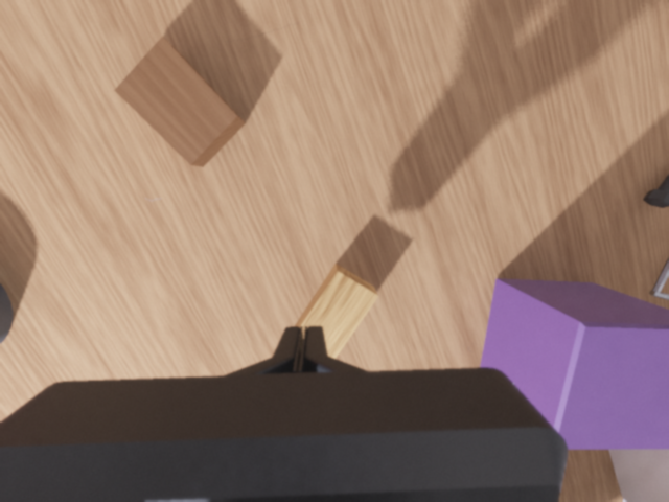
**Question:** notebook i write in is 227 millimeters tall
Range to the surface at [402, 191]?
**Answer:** 145 millimeters

